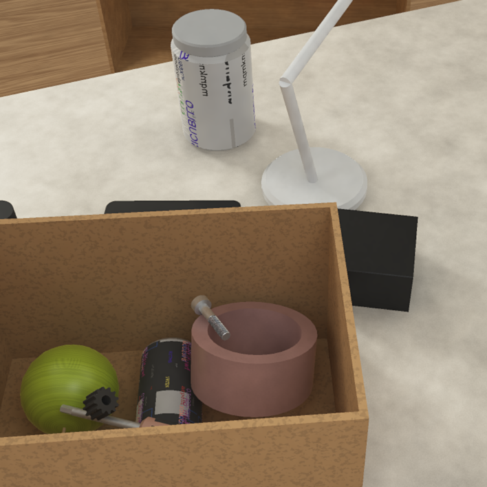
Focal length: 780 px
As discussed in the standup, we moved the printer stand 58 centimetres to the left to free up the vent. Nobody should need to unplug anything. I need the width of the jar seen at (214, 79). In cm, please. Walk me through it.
Distance ≈ 88.2 cm
Edges: (176, 84), (252, 75)
Size in the image = √((252 - 176)² + (84 - 75)²) = 77 px
Actual size = distance · size in the image / focal length = 88.2 · 77 / 780 = 8.7 cm
